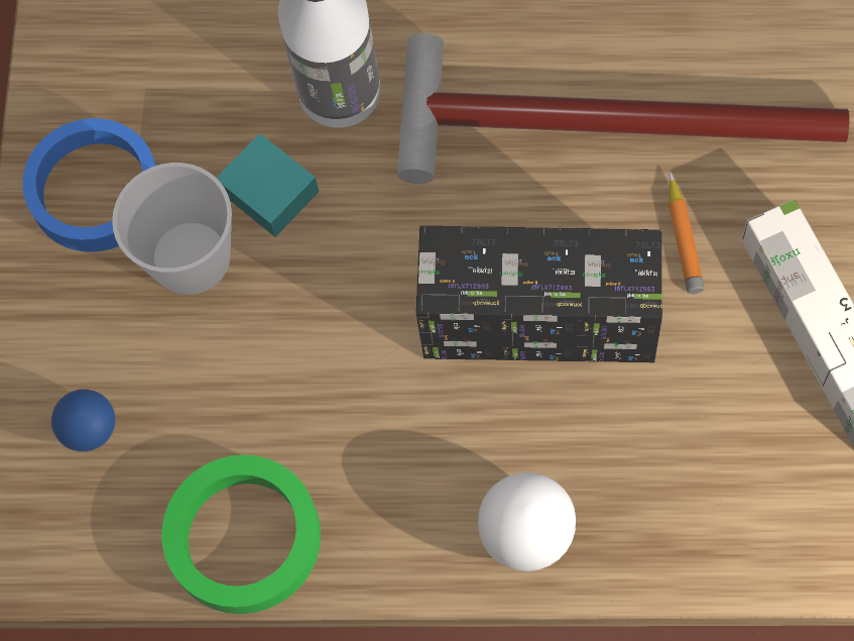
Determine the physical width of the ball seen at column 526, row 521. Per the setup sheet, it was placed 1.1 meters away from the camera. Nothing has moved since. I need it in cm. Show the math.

Distance = 110.0 cm, as given
Edge pixels: (478, 521), (575, 521)
Apparent span = 575 - 478 = 97 px
Focal length ≈ 1970 px
Physical span = distance * apparent span / focal length = 110.0 * 97 / 1970 = 5.4 cm
